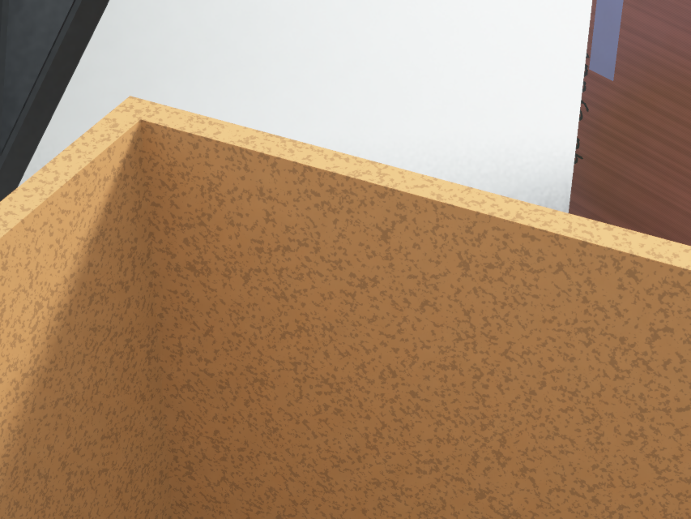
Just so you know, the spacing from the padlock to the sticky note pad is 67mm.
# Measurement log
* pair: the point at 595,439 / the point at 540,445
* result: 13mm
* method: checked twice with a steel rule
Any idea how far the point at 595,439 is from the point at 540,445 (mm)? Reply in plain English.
Using the given value, 13mm.
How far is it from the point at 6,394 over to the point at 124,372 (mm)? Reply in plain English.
47mm
